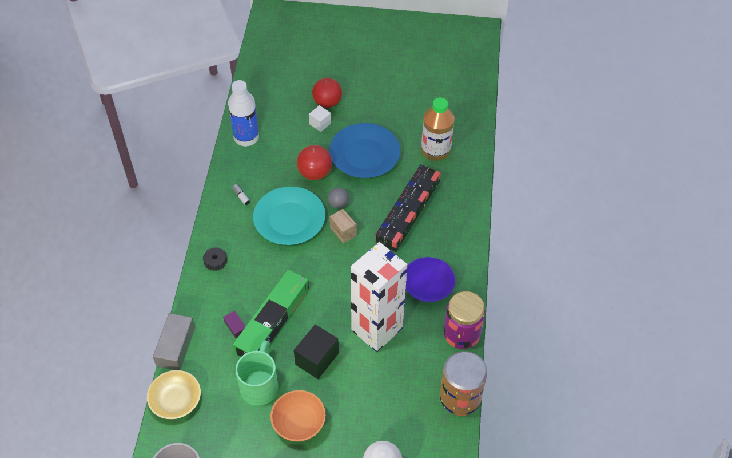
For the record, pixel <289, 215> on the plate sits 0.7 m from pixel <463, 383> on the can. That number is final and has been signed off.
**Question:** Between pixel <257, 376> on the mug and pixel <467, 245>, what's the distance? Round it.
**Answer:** About 0.6 m.

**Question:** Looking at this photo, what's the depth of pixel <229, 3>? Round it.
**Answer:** About 4.7 m.

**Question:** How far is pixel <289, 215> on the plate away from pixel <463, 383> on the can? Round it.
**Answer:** 0.7 m.

